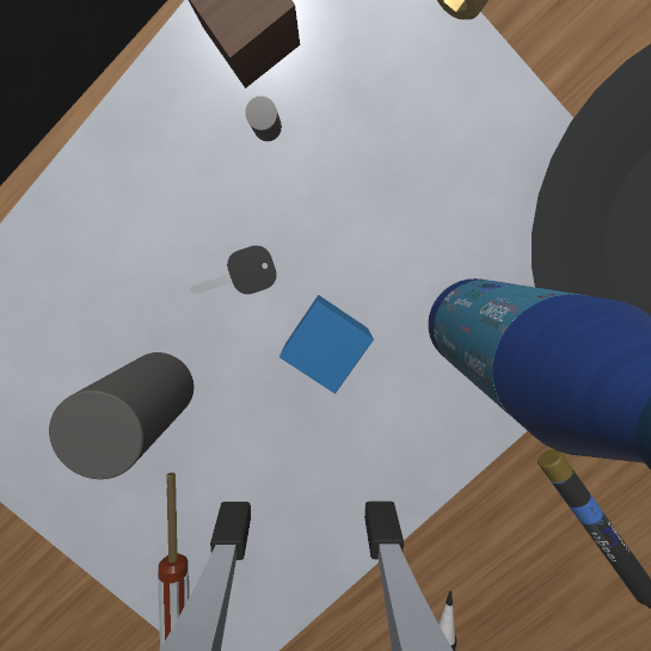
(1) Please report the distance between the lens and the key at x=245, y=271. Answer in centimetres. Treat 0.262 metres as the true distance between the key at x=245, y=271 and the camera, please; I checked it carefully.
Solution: 26.2 centimetres
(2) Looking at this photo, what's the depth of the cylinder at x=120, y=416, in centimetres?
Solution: Approx. 19.8 centimetres
